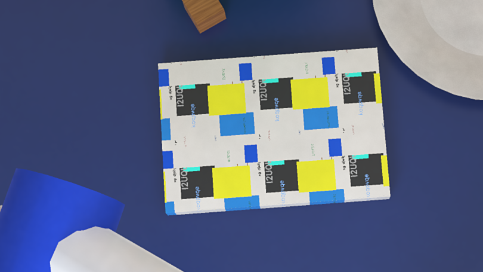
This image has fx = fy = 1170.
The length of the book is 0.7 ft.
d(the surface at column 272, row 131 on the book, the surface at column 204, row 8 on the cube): 0.5 ft.
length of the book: 0.7 ft.
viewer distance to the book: 3.7 ft.
